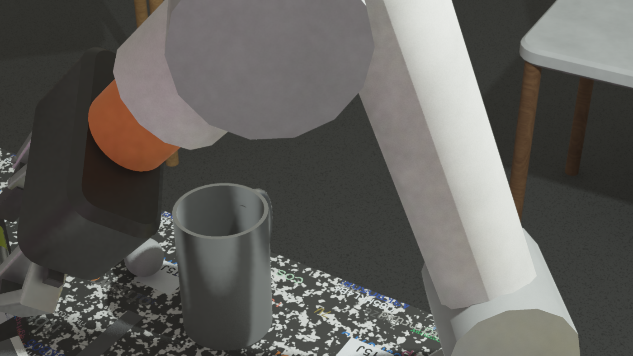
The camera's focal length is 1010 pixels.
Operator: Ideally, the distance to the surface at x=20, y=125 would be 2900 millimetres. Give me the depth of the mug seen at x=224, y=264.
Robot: 714 millimetres.
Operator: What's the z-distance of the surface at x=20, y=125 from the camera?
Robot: 2277 millimetres.
